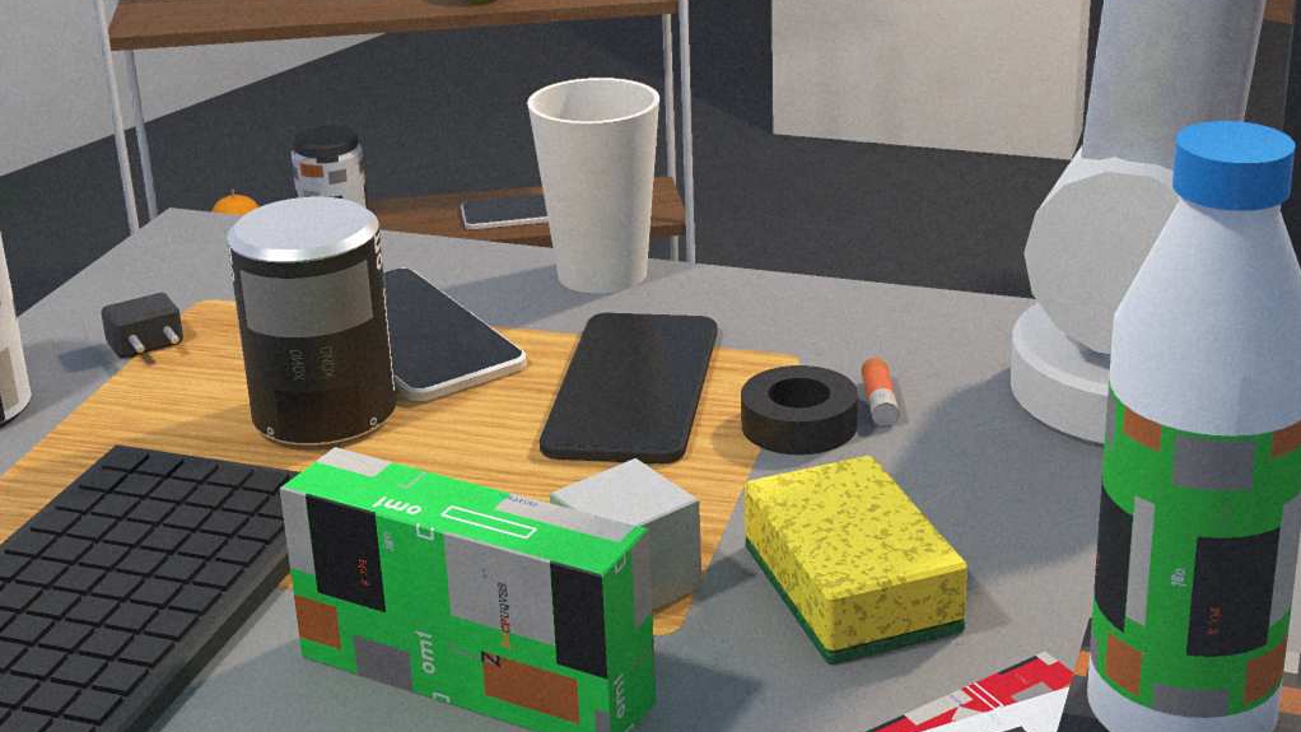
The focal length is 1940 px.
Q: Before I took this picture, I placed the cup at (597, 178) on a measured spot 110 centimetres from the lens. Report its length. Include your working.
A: Distance from the camera = 110.0 cm (given)
Endpoints: (593, 78), (593, 292)
Span in the image = 292 − 78 = 214 px
Real span = distance from the camera × span in the image / focal length = 110.0 × 214 / 1940 = 12.1 cm
